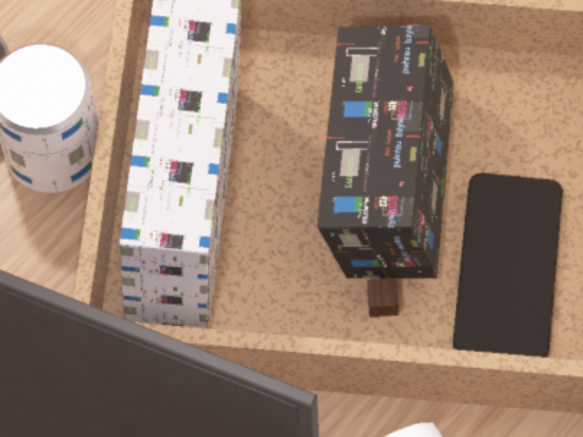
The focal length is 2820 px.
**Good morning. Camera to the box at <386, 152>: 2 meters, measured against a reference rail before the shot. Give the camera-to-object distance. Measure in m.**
The stated value is 2 meters.

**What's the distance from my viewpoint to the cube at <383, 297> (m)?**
The depth is 2 meters.

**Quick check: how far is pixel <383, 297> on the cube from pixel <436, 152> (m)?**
0.1 meters

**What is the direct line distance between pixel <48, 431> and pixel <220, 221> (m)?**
It comes to 0.3 meters.

